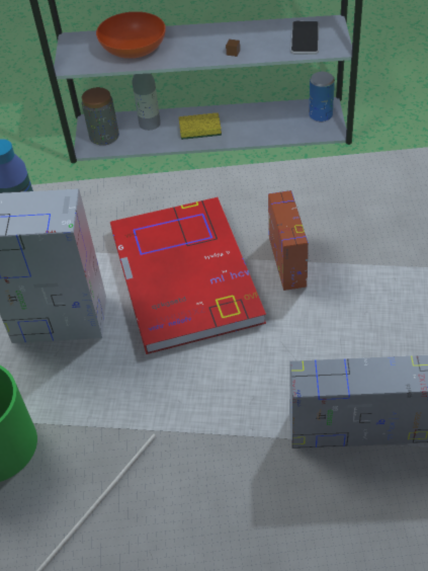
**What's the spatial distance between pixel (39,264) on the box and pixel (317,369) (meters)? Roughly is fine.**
0.29 metres

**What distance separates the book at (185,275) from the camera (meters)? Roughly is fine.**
0.94 metres

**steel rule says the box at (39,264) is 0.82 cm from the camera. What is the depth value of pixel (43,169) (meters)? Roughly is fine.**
2.22 metres

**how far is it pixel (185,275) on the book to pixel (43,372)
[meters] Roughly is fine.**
0.19 metres

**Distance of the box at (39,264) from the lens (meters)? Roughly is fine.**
That 0.82 cm doesn't fit this picture. I'd estimate 0.82 metres.

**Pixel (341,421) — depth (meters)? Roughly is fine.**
0.76 metres

